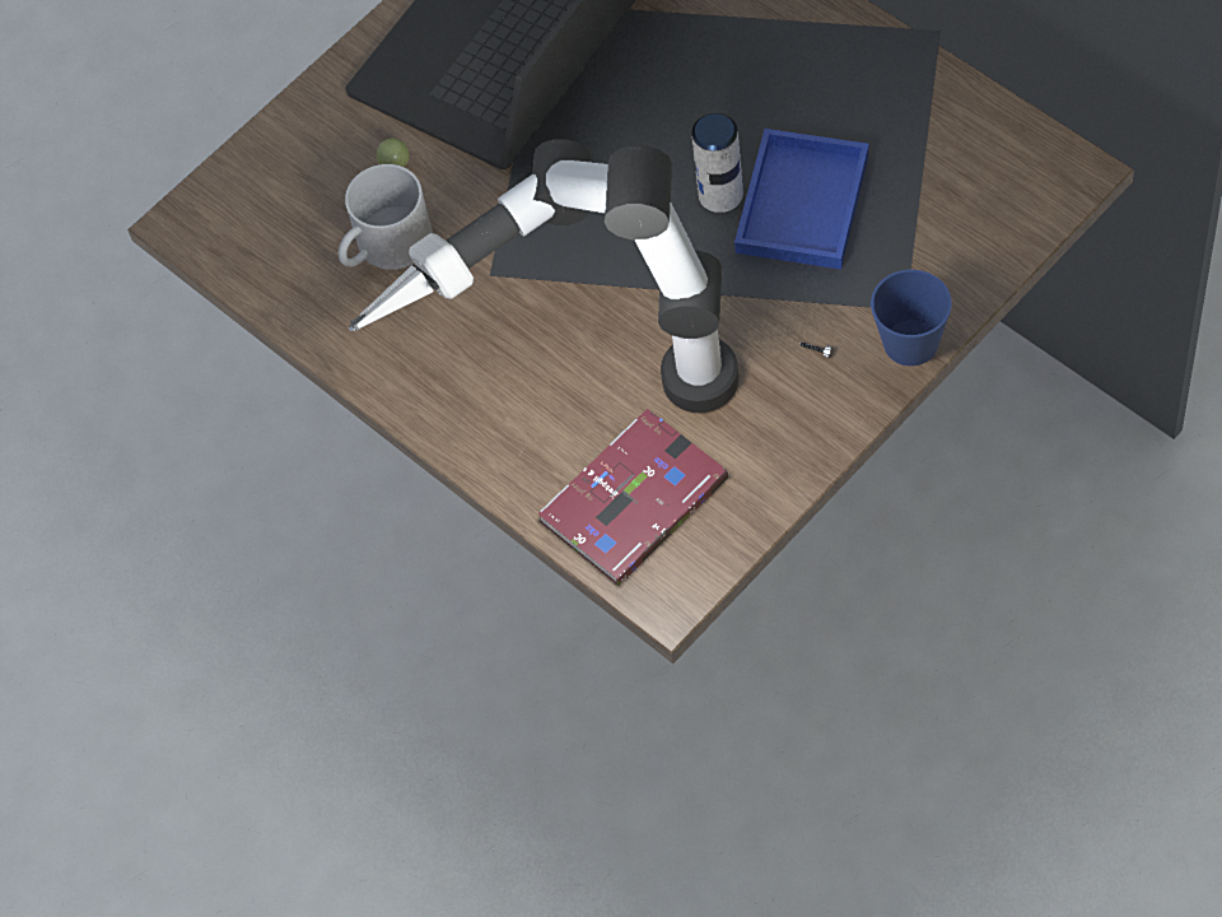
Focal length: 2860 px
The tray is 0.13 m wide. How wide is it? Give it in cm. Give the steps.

True span ≈ 13.0 cm (from the question)
Answer: 13.0 cm
